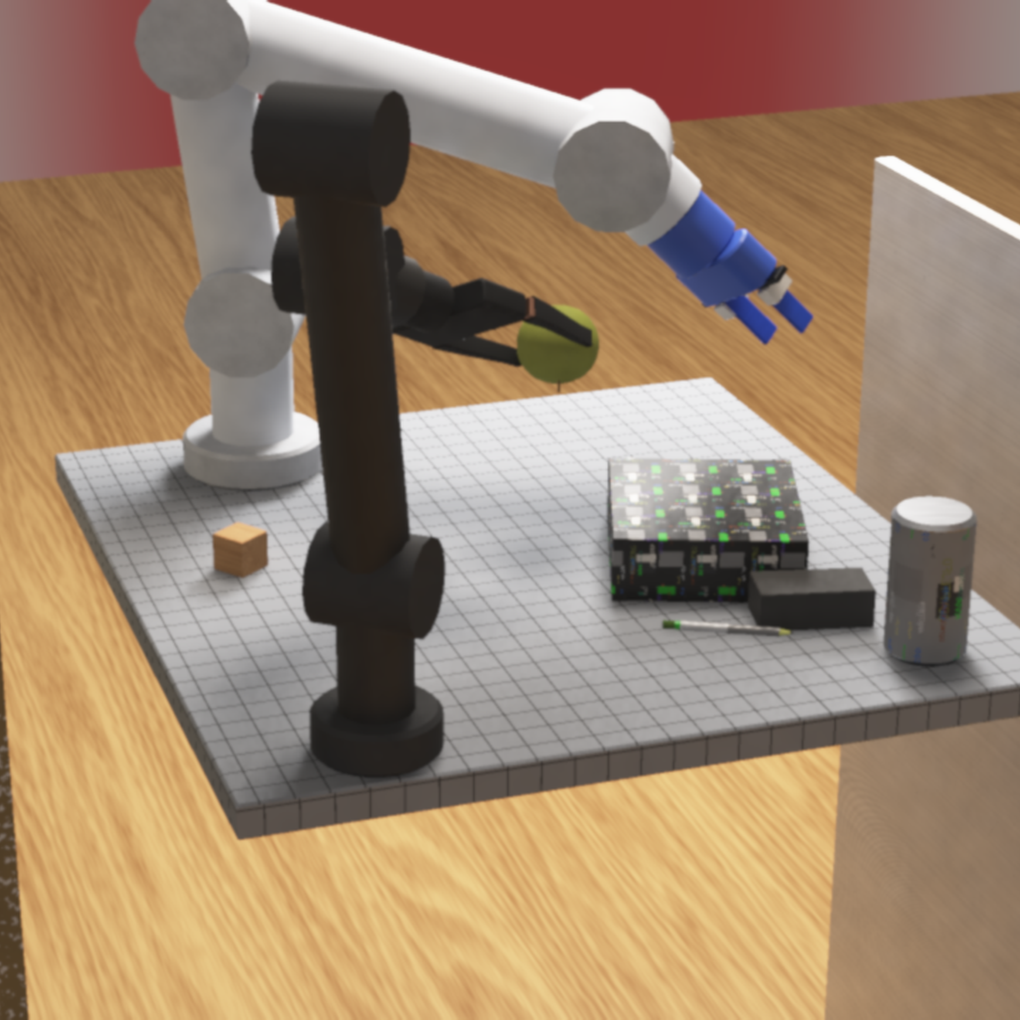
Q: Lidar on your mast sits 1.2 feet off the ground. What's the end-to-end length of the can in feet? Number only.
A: 0.4
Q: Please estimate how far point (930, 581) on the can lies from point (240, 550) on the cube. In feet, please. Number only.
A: 1.9
